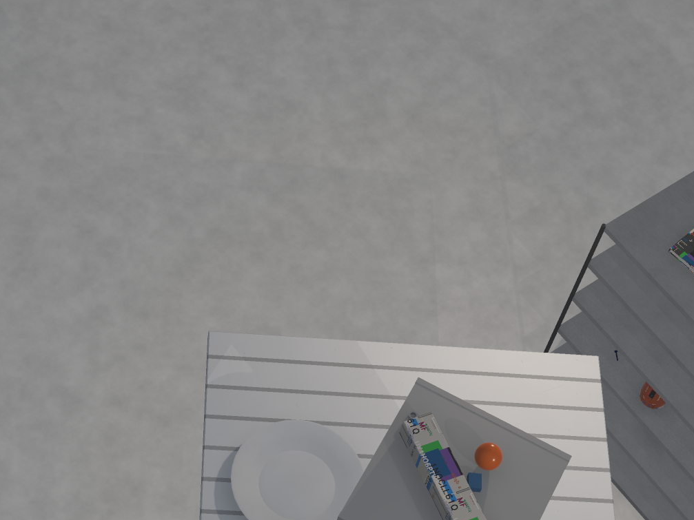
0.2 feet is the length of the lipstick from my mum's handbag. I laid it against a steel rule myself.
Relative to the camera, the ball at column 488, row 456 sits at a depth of 7.9 feet.
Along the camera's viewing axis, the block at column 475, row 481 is 7.9 feet out.
